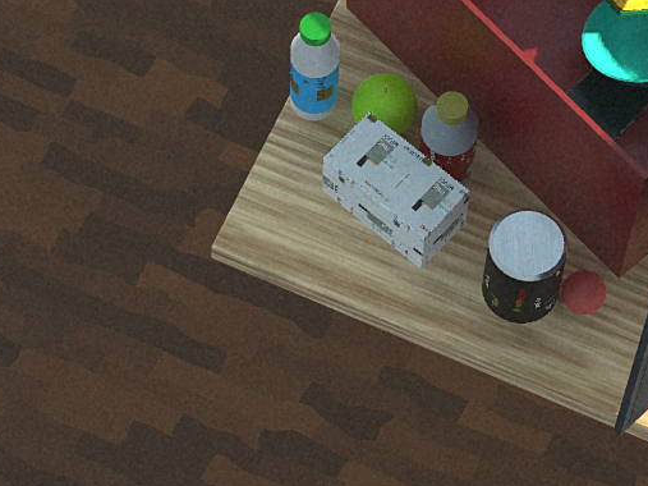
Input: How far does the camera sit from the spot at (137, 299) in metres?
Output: 3.67 m
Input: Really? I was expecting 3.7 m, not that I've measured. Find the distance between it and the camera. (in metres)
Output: 3.67 m
